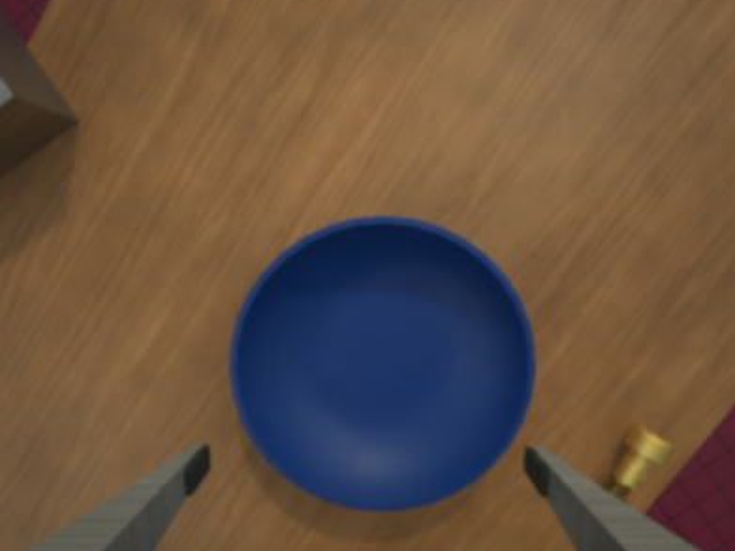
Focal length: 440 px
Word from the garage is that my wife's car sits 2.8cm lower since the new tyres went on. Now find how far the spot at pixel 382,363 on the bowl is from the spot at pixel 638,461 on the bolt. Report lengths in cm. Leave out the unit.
13.4
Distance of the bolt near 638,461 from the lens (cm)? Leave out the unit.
20.6
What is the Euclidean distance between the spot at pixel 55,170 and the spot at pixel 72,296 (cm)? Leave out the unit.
6
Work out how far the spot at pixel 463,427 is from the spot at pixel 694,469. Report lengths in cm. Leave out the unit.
13
